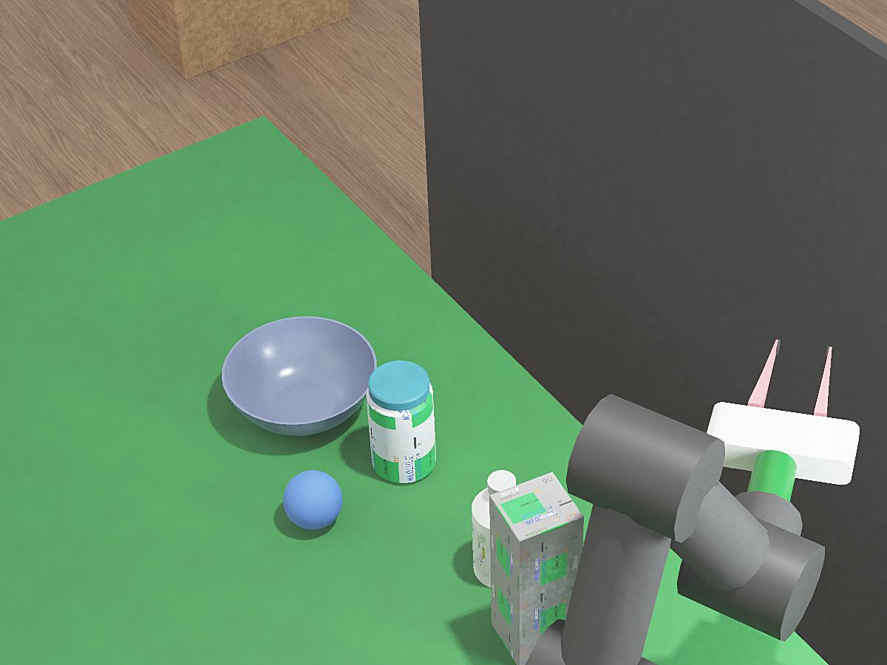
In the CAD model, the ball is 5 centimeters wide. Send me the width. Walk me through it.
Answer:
True size: about 5.0 cm (from the question)
Answer: 5.0 cm
